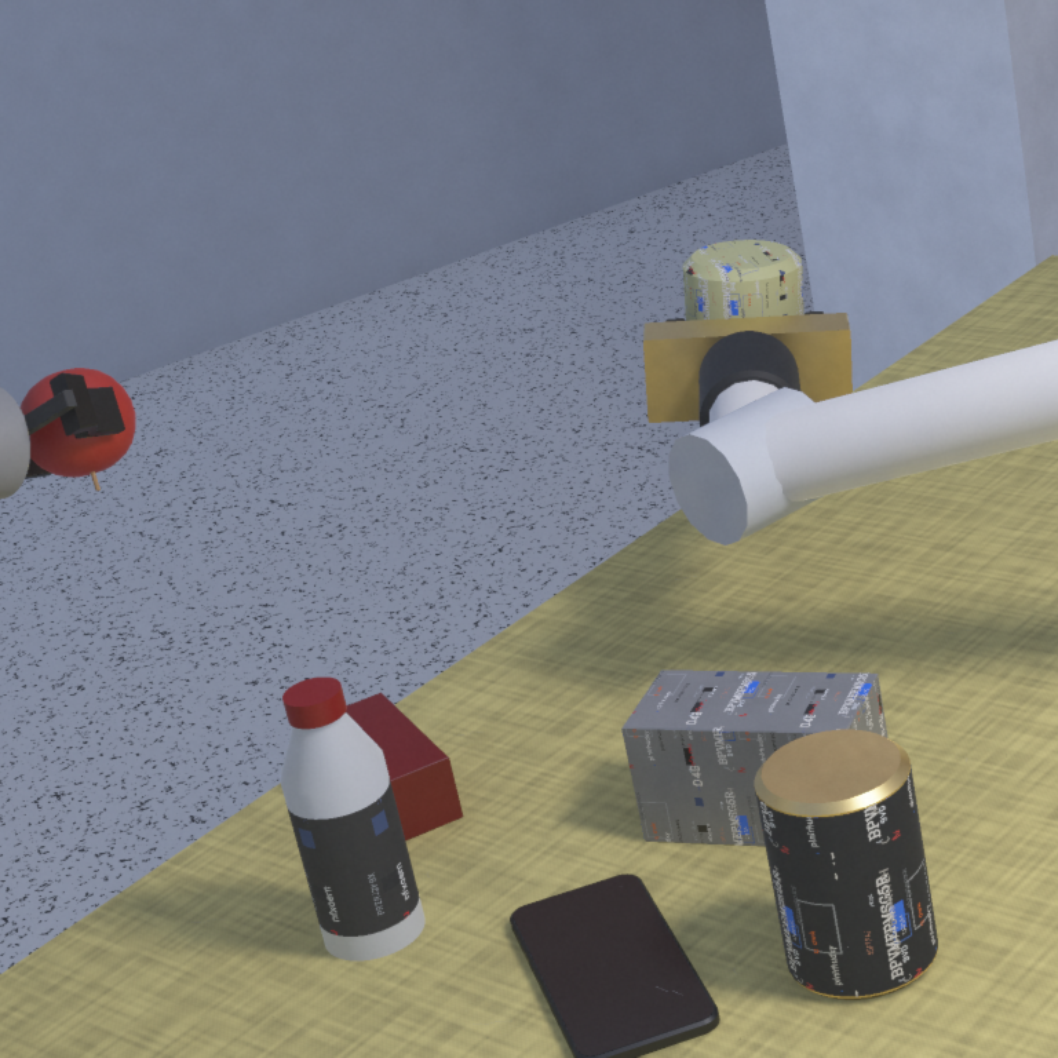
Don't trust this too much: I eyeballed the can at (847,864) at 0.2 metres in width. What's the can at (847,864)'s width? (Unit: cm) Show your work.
Depth ~ 120.4 cm
Edge pixels: (772, 876), (923, 853)
Apparent size = sqrt((923 - 772)**2 + (876 - 853)**2) = 153 px
Focal length ~ 2570 px
Physical size = depth * apparent size / focal length = 120.4 * 153 / 2570 = 7.2 cm
